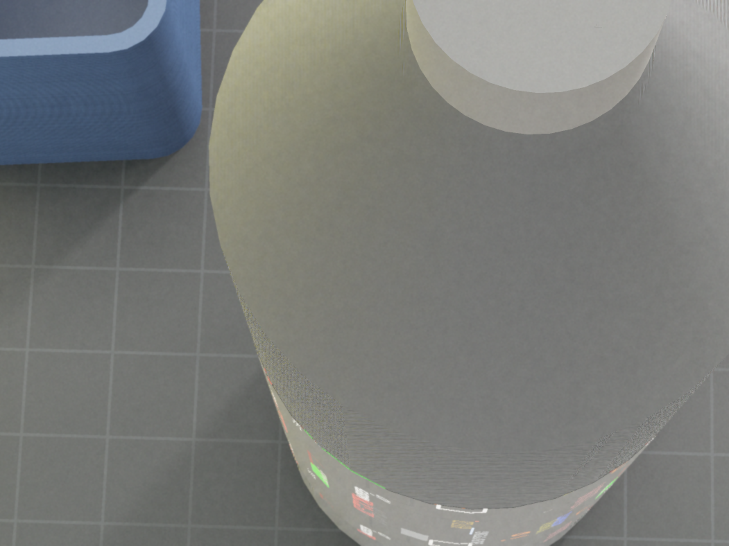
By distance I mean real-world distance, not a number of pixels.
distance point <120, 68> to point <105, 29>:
8.1 centimetres
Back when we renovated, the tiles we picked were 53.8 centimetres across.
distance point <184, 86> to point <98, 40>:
5.4 centimetres
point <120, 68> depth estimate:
47.3 centimetres
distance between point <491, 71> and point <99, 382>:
32.3 centimetres
